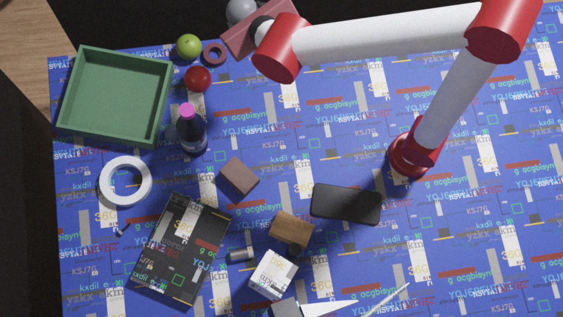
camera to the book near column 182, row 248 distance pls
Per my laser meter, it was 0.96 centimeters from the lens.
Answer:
It looks closer to 121.7 centimeters, so I'd double-check that 0.96 centimeters.
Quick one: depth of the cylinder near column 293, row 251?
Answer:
118.9 centimeters
